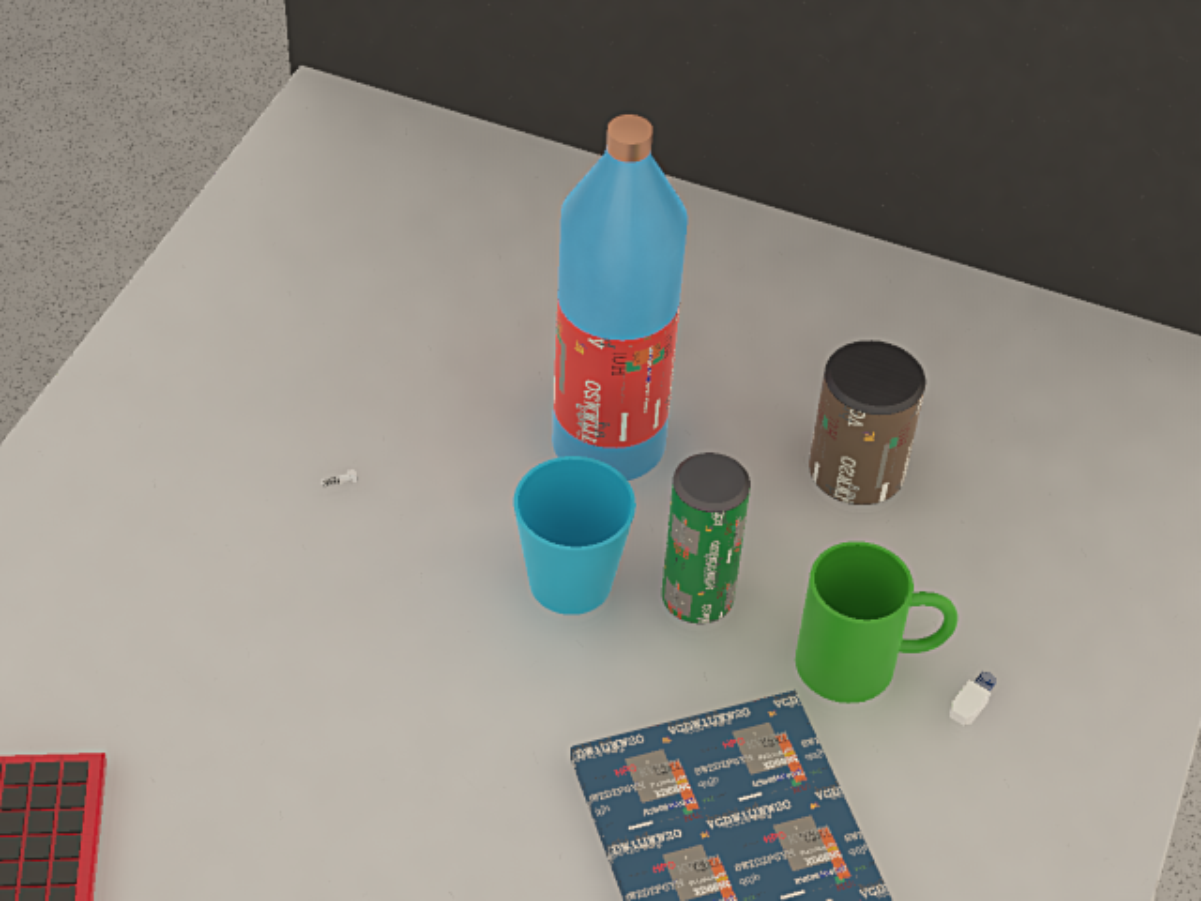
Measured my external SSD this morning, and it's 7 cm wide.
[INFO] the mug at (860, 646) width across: 11 cm
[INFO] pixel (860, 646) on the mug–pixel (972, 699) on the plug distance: 10 cm
